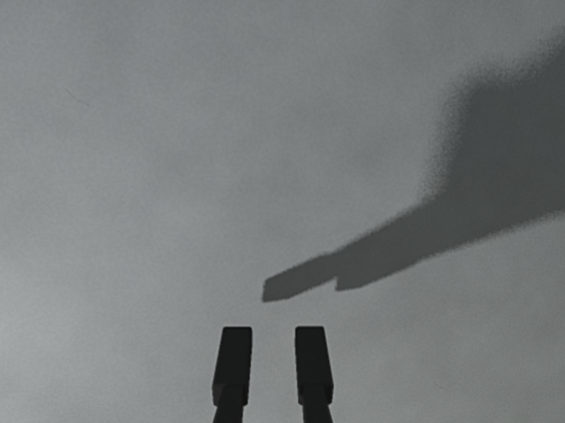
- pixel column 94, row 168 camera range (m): 0.107
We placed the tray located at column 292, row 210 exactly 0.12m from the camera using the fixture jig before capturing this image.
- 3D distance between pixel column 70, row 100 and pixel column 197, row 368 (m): 0.09
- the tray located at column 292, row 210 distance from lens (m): 0.12
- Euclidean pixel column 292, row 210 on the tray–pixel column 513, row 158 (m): 0.081
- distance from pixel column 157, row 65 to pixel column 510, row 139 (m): 0.117
